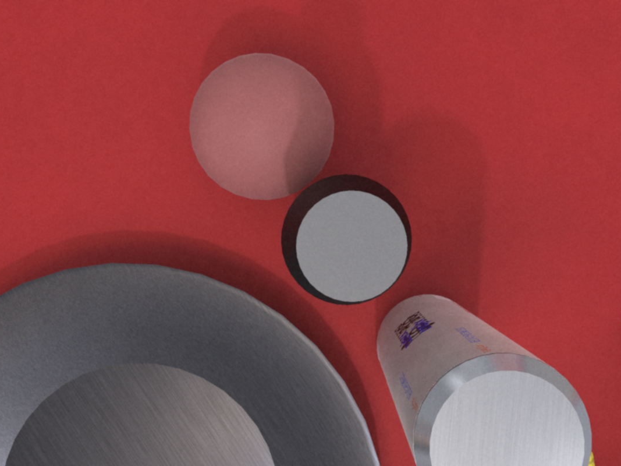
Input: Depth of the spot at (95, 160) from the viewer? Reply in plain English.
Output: 29.5 centimetres.
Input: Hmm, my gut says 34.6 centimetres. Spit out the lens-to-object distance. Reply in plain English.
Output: About 29.5 centimetres from the camera.
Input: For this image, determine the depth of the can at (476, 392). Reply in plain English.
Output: That's 15.8 centimetres.
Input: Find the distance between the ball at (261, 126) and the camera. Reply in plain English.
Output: Its depth is about 22.6 centimetres.
